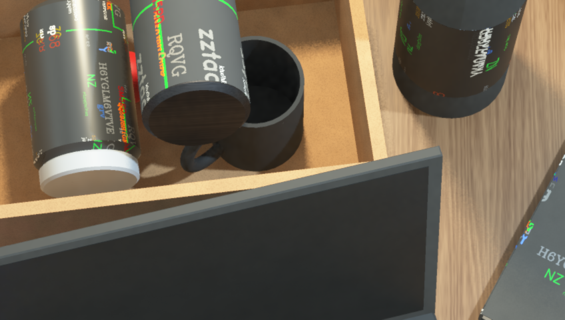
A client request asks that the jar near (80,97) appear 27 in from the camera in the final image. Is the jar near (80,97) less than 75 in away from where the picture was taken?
Yes

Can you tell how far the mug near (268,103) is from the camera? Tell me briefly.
Approximately 53.7 in.

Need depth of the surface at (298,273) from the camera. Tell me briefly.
I'd say 47.2 in.

